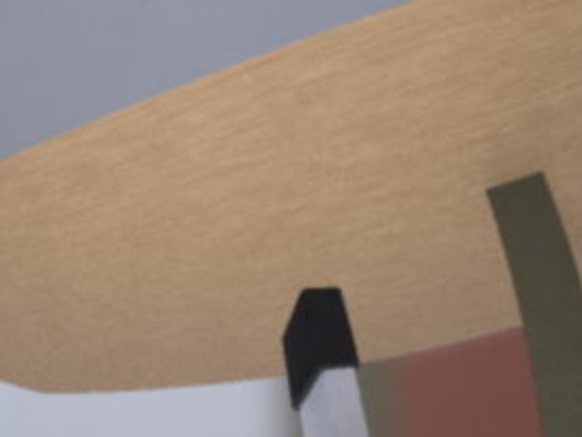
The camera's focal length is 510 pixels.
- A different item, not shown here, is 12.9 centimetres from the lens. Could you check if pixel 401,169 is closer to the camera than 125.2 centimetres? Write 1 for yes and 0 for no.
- 0
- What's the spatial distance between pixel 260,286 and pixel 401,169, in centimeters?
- 110.3 centimetres
